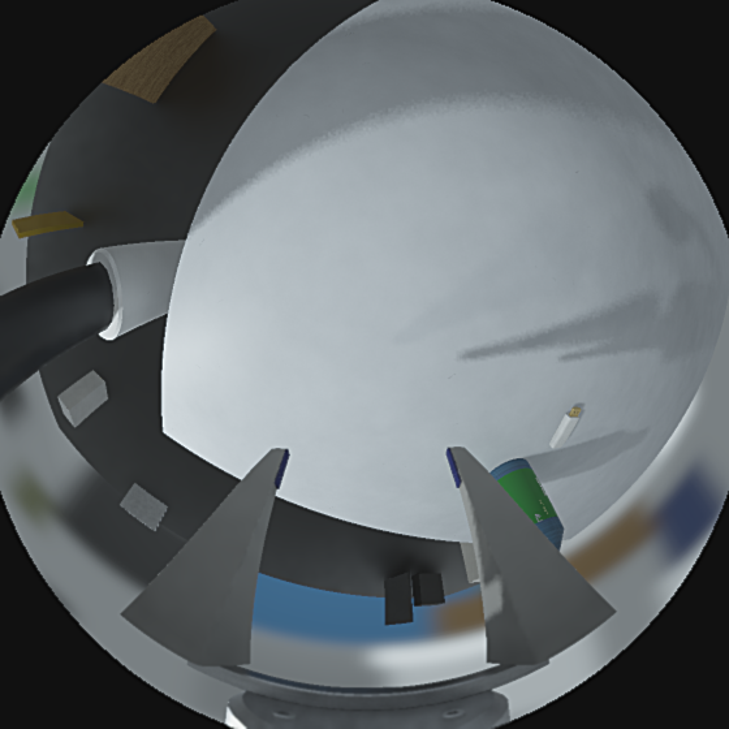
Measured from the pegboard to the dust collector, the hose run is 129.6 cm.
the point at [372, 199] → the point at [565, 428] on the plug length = 26.3 cm
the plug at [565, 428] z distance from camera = 17.7 cm
